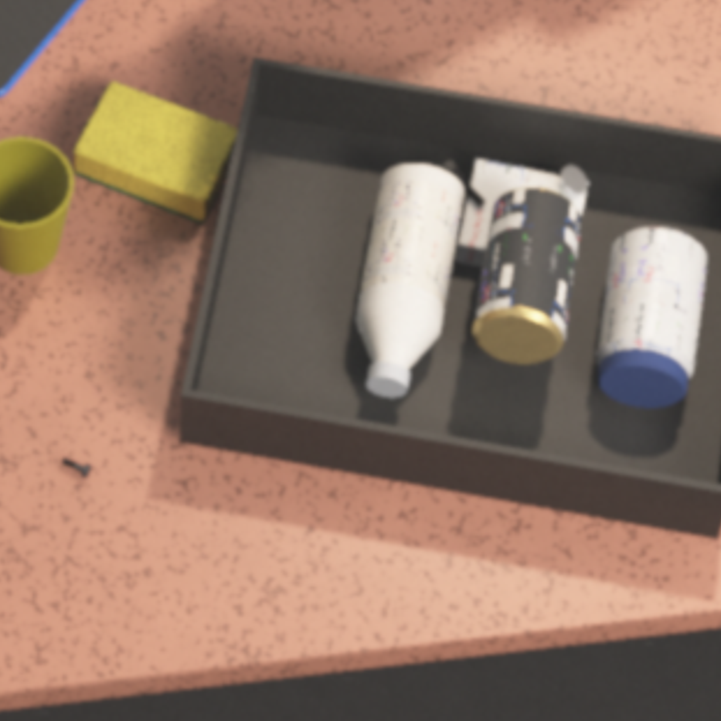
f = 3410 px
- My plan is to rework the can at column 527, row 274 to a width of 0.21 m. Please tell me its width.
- 0.07 m
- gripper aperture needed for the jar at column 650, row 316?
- 0.07 m
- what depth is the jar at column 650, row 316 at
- 2.5 m
